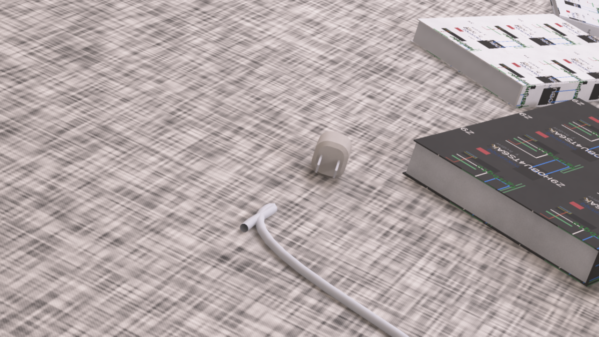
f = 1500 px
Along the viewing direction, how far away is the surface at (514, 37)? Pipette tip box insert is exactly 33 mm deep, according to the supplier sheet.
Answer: Roughly 1376 mm from the viewpoint.
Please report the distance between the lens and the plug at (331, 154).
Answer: It's roughly 1039 mm from the lens.
